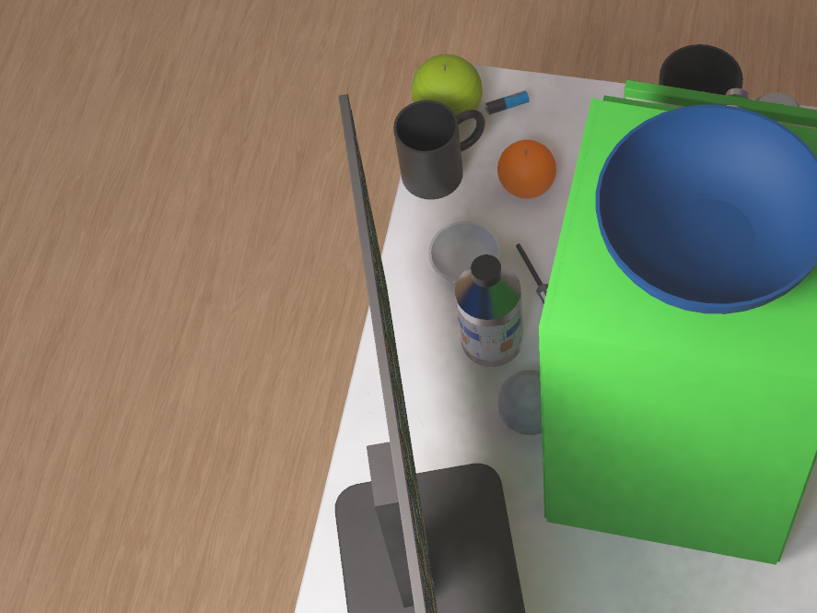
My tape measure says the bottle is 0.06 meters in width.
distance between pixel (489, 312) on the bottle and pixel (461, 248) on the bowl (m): 0.17
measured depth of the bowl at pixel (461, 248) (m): 1.61
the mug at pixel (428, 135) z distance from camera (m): 1.65
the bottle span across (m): 0.06
